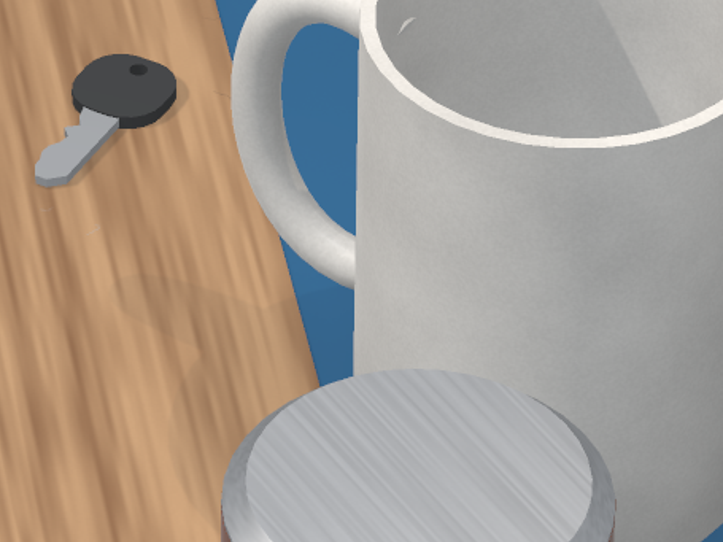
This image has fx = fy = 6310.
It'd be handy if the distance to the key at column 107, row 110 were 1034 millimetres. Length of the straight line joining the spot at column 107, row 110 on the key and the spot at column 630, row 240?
approximately 191 millimetres
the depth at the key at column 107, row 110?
approximately 1324 millimetres
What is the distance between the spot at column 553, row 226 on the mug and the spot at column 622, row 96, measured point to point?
approximately 80 millimetres
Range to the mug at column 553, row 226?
approximately 1162 millimetres
